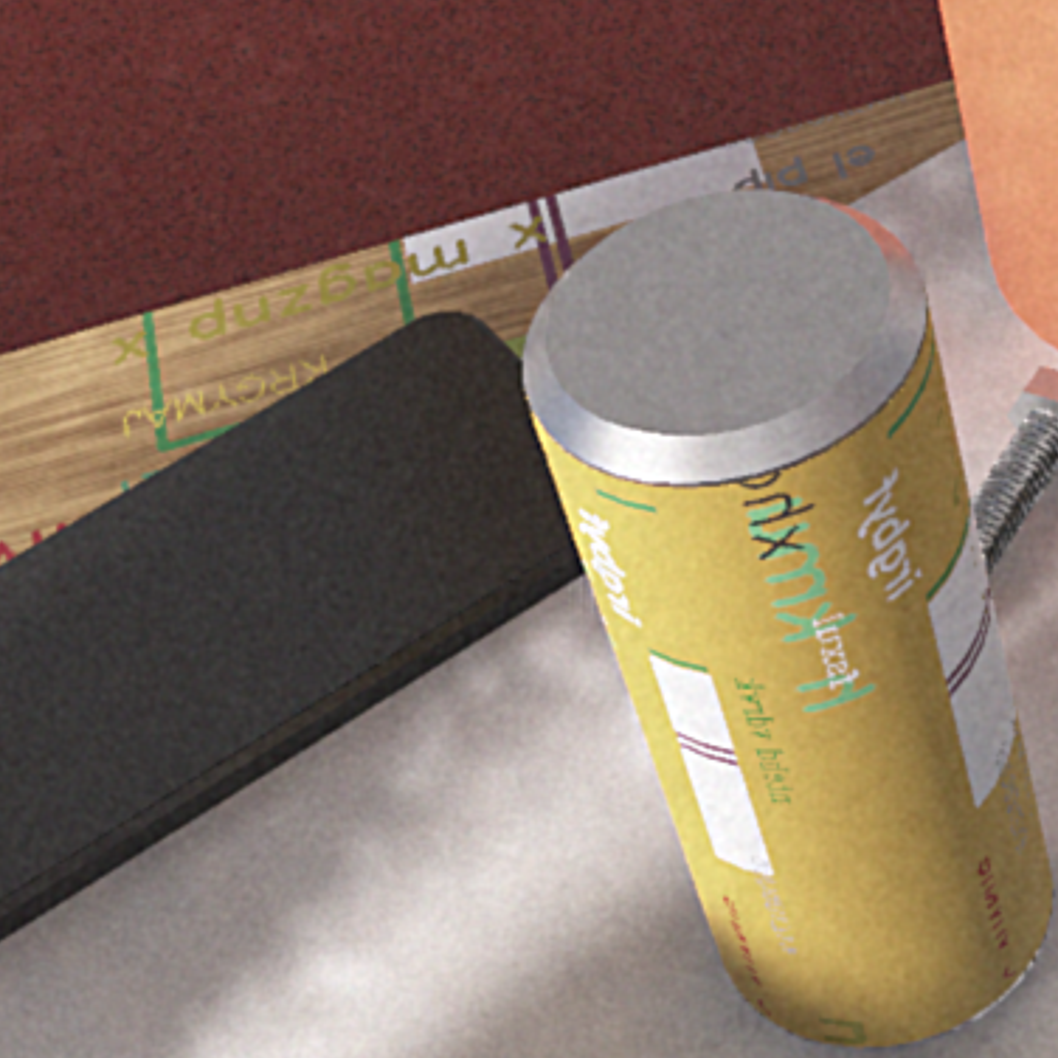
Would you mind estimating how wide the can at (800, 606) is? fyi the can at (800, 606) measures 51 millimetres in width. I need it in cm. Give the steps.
Actual size ≈ 5.1 cm, as given
So the width is 5.1 cm.
